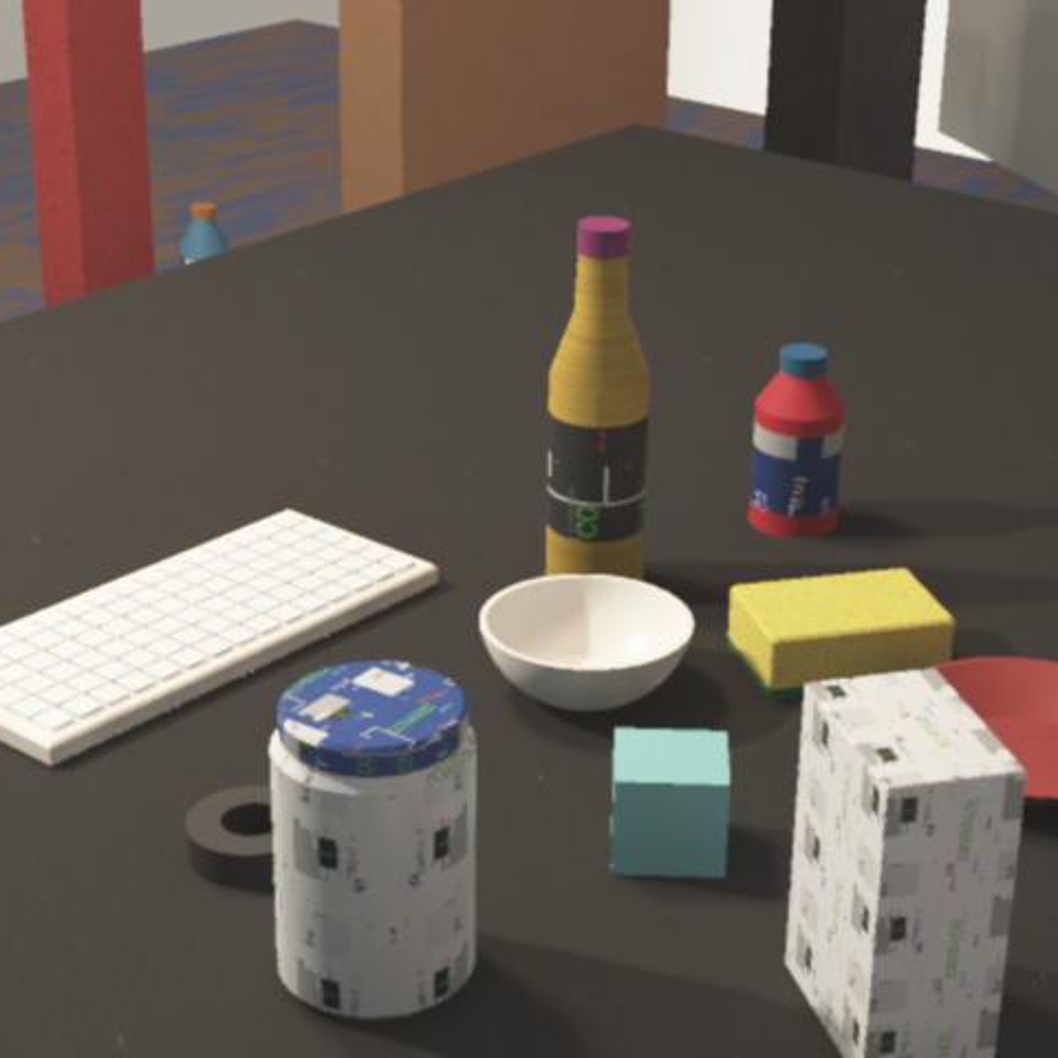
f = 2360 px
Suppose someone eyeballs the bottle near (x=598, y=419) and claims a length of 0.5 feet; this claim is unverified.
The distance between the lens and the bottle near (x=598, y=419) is 4.6 feet.
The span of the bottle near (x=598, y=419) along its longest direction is 0.7 feet.
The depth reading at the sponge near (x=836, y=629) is 4.4 feet.
